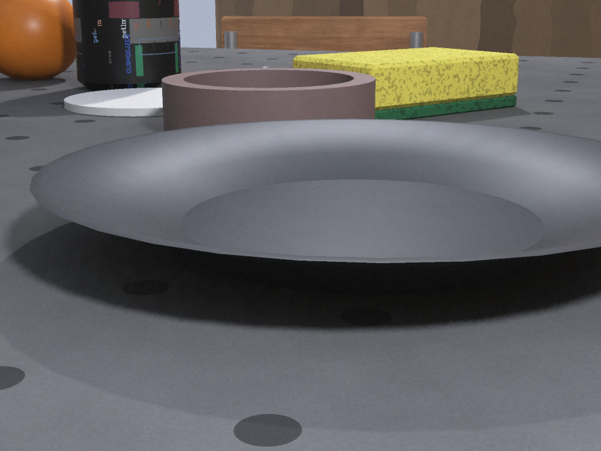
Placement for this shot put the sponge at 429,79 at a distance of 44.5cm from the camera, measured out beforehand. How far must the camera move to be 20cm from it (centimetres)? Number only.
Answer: 24.5
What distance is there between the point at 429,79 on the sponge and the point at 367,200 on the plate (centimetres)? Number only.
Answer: 19.5
